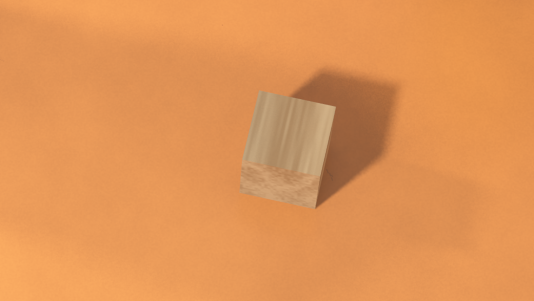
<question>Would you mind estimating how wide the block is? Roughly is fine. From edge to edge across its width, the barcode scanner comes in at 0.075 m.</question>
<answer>0.03 m</answer>
